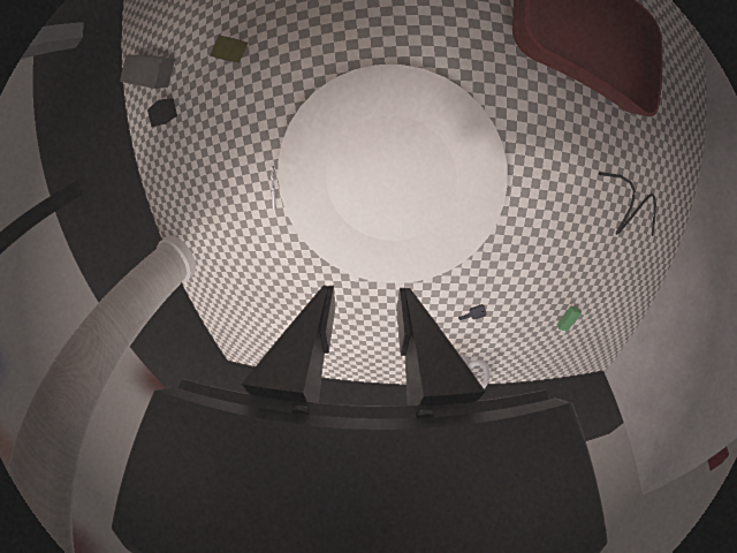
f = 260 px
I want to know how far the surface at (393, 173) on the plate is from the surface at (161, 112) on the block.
~31.6 centimeters

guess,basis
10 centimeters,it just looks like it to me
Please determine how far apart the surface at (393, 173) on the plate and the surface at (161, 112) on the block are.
~31.6 centimeters

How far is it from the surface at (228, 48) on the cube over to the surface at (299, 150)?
~15.2 centimeters

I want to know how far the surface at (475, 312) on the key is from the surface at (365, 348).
~19.5 centimeters

